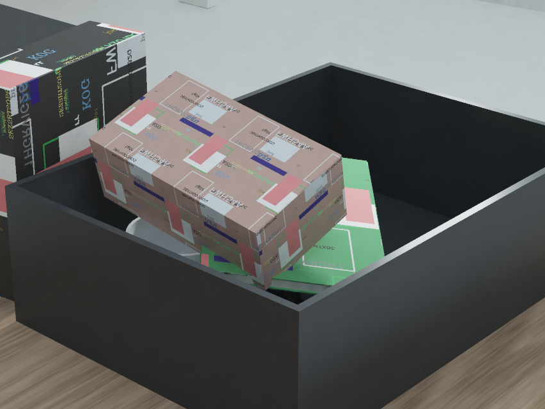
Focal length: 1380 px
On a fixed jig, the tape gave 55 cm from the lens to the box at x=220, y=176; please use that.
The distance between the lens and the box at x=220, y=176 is 55 cm.
